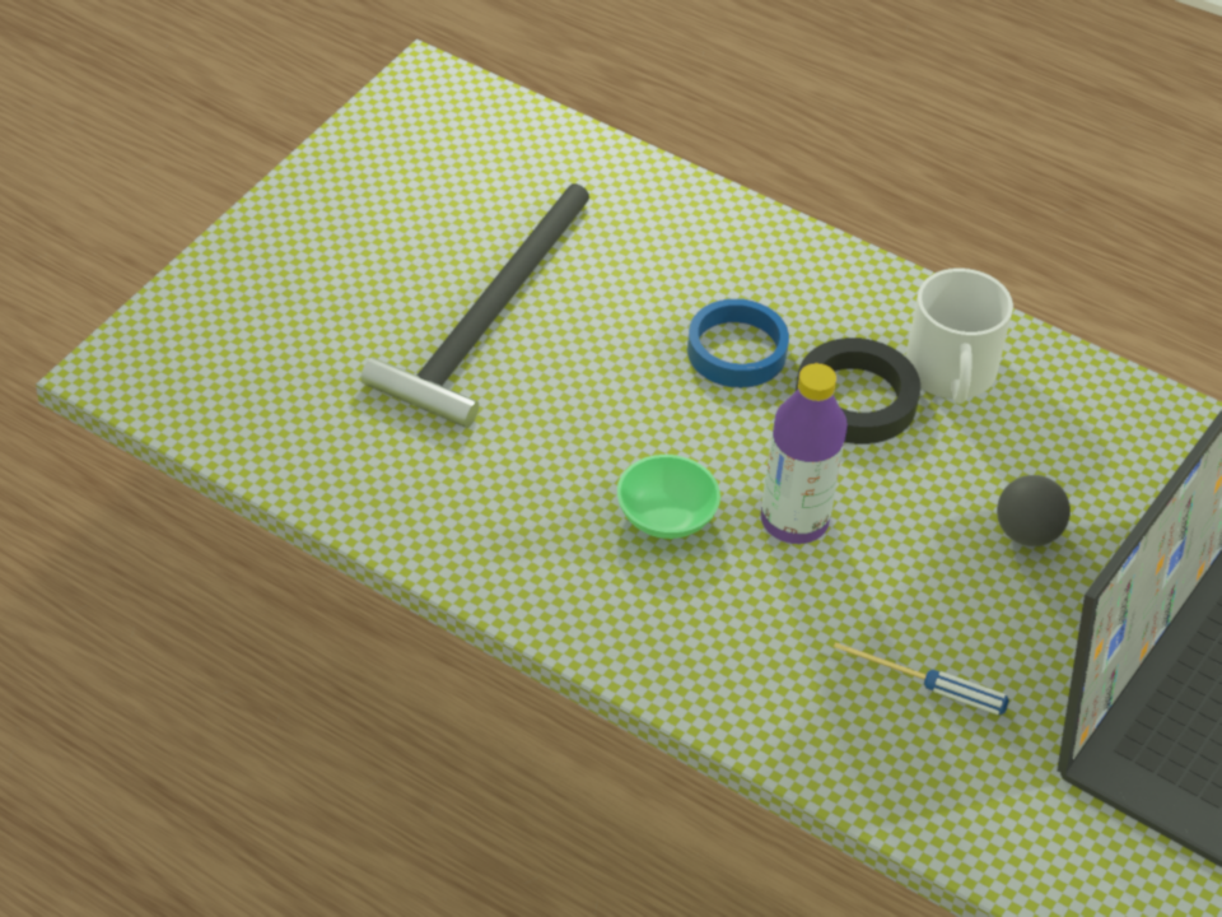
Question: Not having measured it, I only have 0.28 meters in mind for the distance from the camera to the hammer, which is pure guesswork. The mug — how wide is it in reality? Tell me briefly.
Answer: The physical width of the mug comes out to 0.08 meters.

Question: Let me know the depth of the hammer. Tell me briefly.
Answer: Measured from the camera, the hammer is 2.38 meters away.

